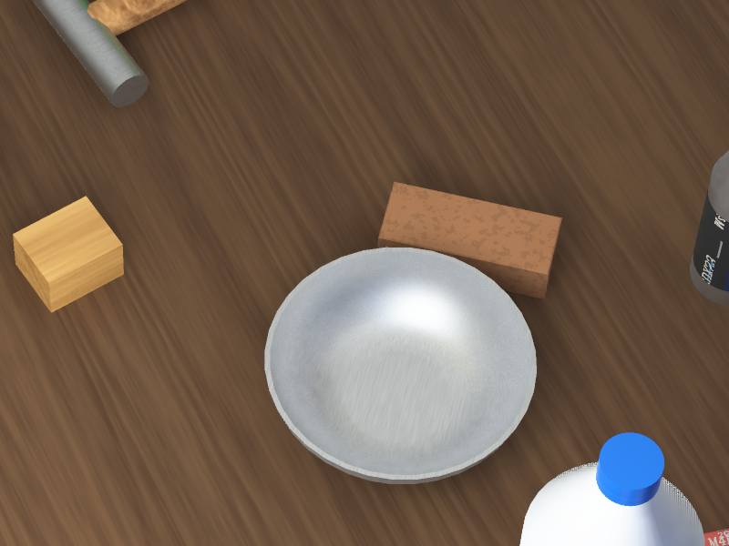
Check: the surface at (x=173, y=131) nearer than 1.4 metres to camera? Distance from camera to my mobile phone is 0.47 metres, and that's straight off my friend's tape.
No.
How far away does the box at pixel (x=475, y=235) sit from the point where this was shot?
It's about 1.87 metres away.
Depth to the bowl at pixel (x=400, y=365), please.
About 1.85 metres.
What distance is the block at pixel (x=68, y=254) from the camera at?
That's 1.85 metres.
